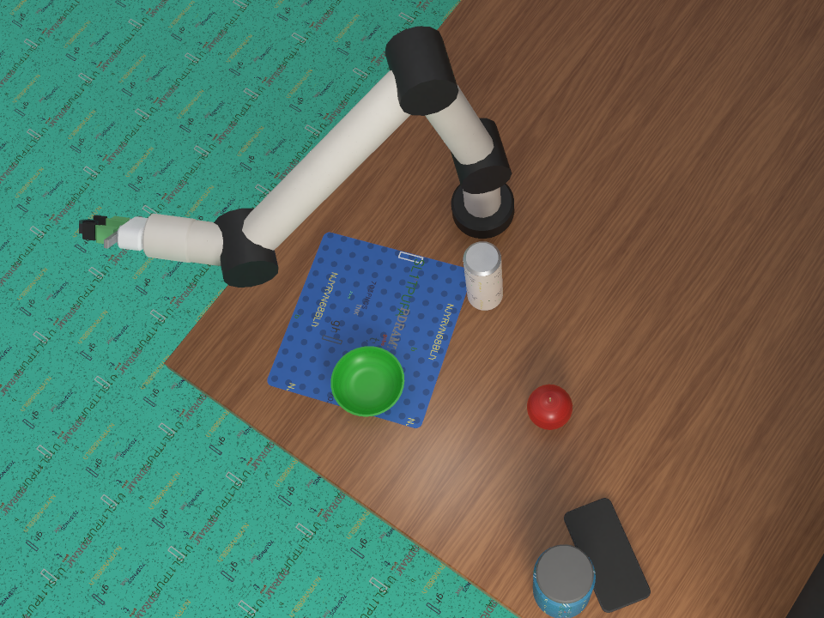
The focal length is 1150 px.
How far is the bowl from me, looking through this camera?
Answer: 1.68m.
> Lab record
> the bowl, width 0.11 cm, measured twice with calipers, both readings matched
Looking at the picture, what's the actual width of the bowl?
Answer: Roughly 0.11m. The 0.11 cm figure must have the wrong number or unit.
